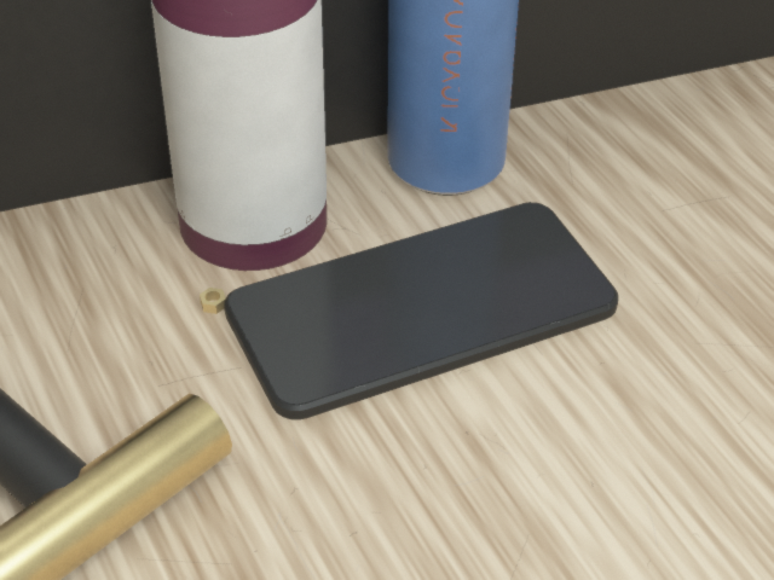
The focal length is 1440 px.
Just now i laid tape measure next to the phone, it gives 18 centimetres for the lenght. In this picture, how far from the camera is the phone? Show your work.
Real size = 18.0 cm (given)
Edges: (249, 360), (584, 251)
Size in the image = √((584 − 249)² + (360 − 251)²) = 352 px
Distance from the camera = focal length × real size ÷ size in the image = 1440 × 18.0 ÷ 352 = 73.6 cm
